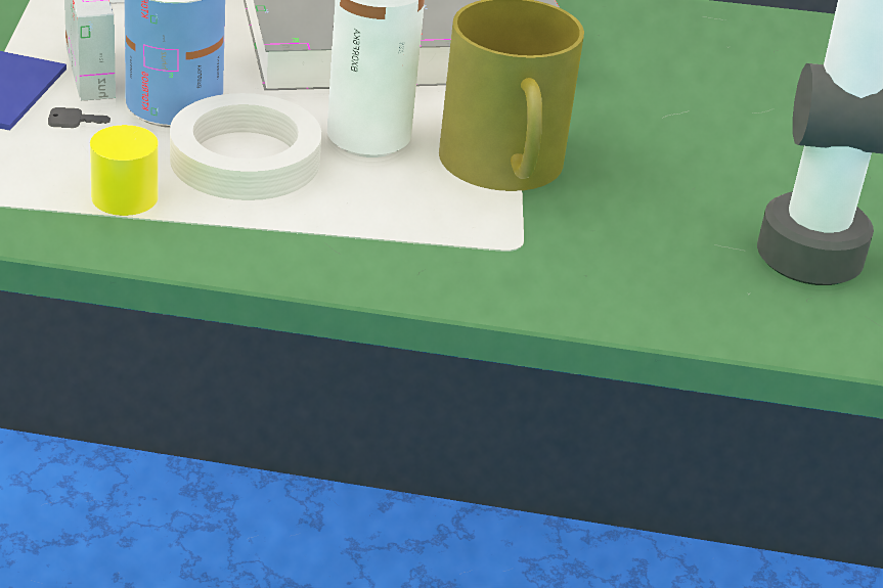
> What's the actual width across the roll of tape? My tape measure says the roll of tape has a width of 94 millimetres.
94 millimetres.
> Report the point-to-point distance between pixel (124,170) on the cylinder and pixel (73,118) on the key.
121 millimetres.
